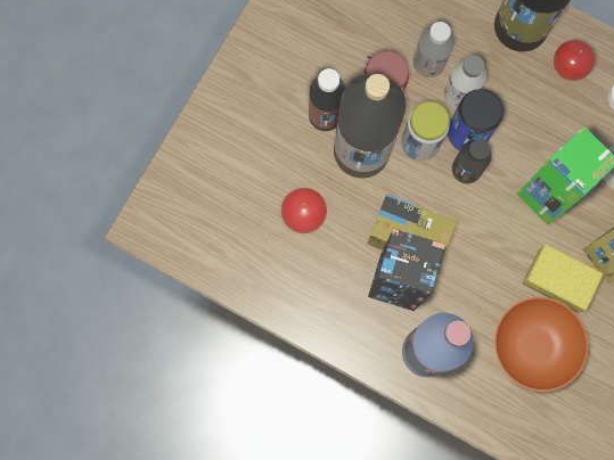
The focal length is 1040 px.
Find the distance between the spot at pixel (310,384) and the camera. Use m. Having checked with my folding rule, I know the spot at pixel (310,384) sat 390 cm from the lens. It's 3.9 m, as stated.
